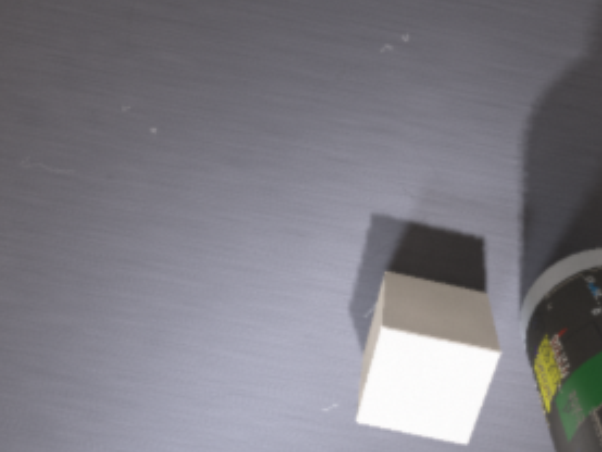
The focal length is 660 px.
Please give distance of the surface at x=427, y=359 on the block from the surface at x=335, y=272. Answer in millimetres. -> 62 millimeters or so.
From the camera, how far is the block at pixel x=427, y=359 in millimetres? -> Close to 244 millimeters.
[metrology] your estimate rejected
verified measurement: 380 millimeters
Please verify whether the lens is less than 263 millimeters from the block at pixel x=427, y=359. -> no
